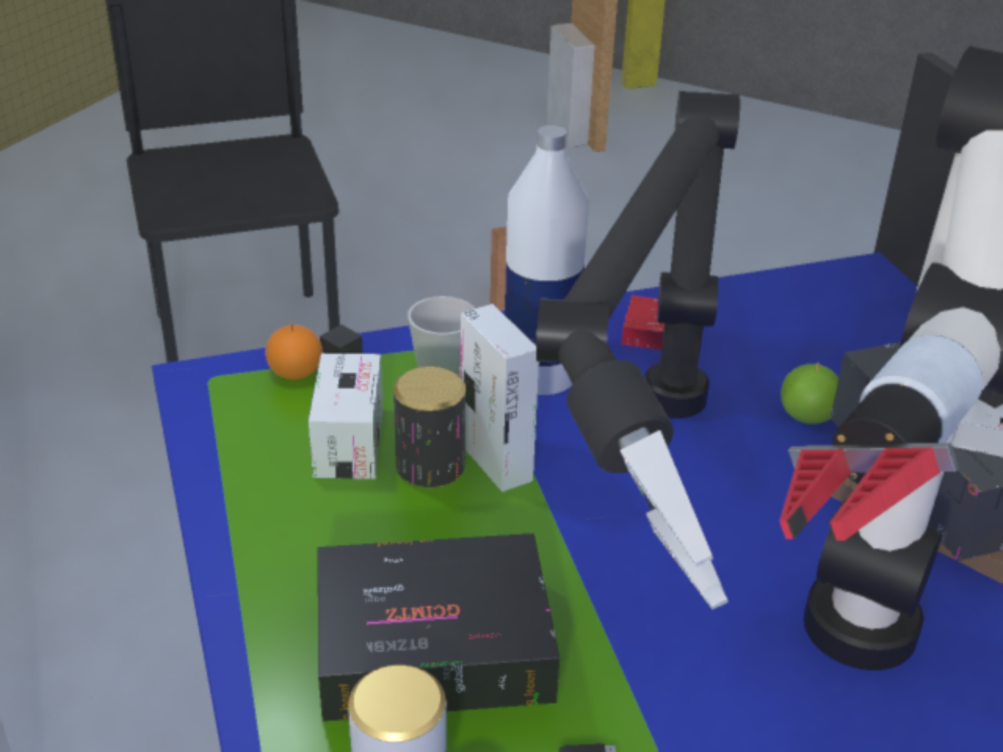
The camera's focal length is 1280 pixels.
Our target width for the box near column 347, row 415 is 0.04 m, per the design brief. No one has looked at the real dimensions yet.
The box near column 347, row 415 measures 0.08 m across.
